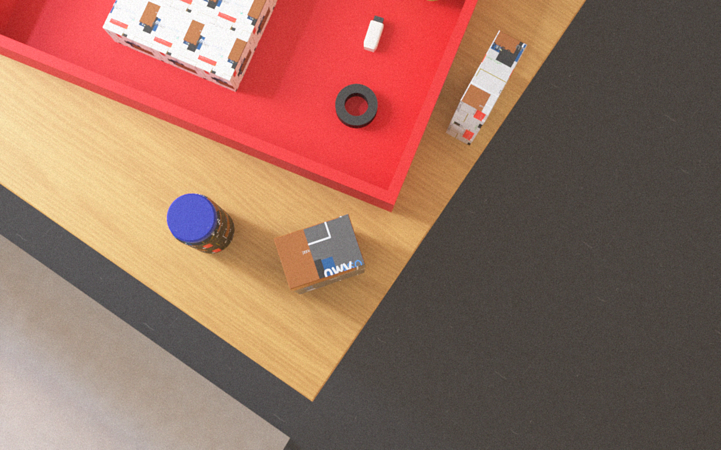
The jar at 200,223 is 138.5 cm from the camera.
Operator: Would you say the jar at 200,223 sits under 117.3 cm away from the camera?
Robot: no
